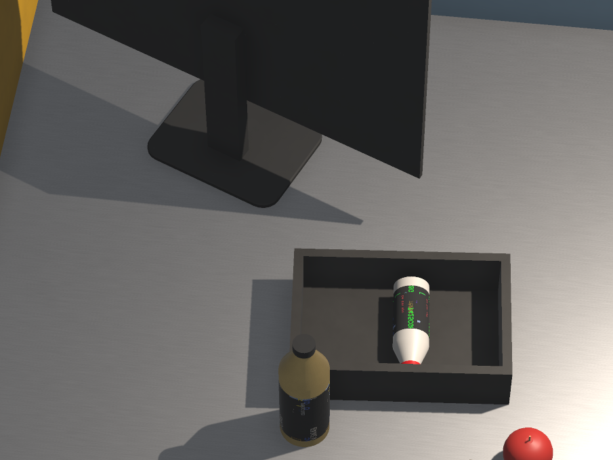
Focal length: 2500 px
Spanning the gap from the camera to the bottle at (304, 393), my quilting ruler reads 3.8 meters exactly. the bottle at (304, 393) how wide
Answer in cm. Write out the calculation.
Distance from the camera ≈ 380.0 cm (from the question)
Endpoints: (279, 390), (329, 390)
Span in pixels = 329 - 279 = 50 px
True span = distance from the camera * span in pixels / focal length = 380.0 * 50 / 2500 = 7.6 cm
